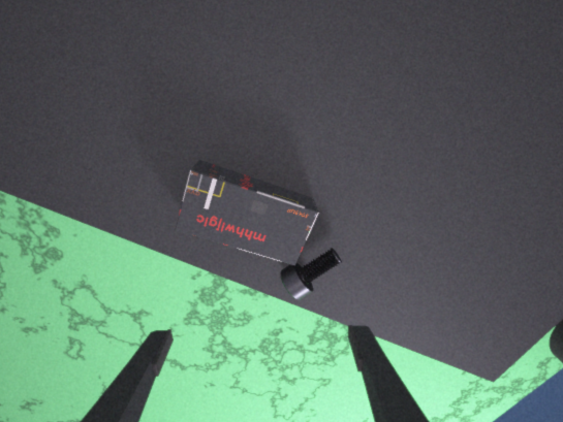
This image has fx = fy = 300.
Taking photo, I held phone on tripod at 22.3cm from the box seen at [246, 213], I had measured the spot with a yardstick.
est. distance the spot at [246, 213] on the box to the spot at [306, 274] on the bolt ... 8cm
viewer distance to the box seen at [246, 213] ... 22.3cm
